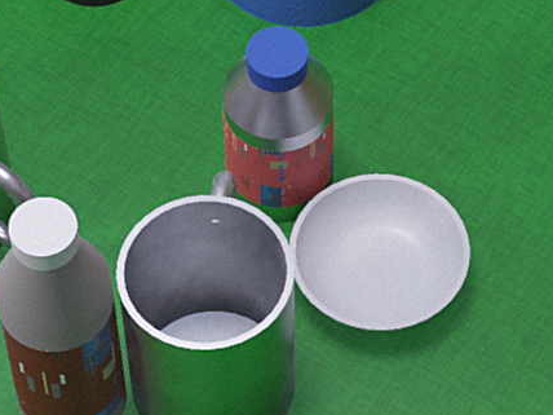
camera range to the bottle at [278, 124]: 126.3 cm.
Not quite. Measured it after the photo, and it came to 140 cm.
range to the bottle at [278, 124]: 140 cm.
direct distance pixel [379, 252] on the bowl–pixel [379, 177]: 4.2 cm.
